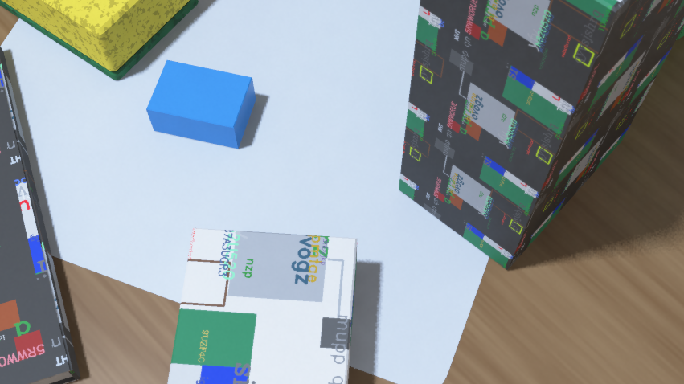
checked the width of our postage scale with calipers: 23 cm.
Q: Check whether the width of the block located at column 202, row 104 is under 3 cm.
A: nope
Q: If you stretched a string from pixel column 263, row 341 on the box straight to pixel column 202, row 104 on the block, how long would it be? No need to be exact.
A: 13 cm
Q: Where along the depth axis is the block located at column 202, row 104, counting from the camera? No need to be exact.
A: 40 cm
